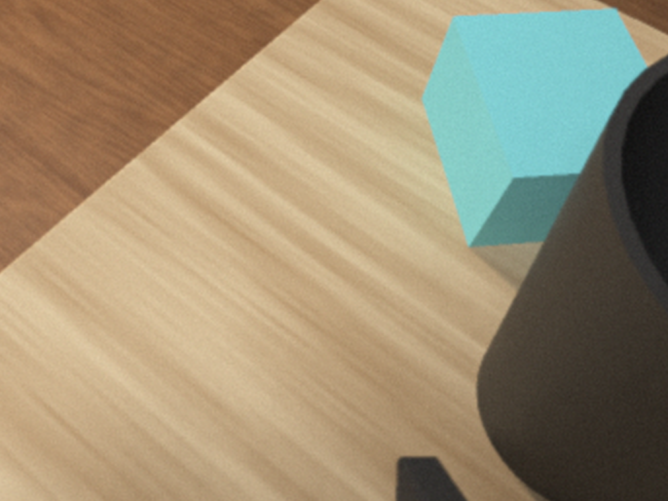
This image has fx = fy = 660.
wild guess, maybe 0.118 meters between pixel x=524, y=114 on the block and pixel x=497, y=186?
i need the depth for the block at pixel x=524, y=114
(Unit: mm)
Approx. 208 mm
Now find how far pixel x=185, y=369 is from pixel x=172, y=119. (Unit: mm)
Approx. 1174 mm
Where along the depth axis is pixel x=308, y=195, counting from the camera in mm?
Approx. 227 mm
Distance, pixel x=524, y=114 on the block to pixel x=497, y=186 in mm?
Approx. 24 mm
